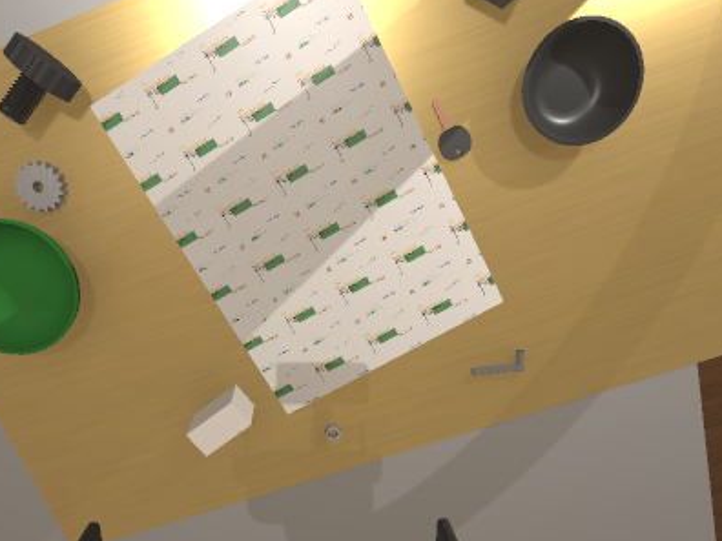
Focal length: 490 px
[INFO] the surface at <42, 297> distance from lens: 37.1 cm
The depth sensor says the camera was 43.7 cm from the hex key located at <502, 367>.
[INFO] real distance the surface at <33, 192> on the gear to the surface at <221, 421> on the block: 23.2 cm
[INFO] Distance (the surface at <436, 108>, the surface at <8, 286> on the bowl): 36.9 cm
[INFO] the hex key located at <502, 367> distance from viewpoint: 43.7 cm
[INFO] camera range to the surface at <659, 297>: 45 cm
